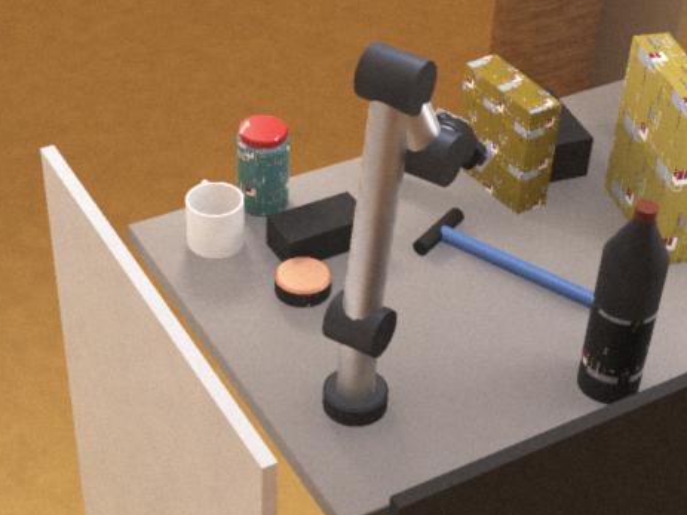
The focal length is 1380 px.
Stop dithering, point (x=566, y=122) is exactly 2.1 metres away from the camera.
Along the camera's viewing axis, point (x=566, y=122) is 2.1 metres out.
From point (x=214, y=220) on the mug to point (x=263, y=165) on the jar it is 0.11 metres.
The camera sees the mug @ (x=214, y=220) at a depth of 1.88 metres.
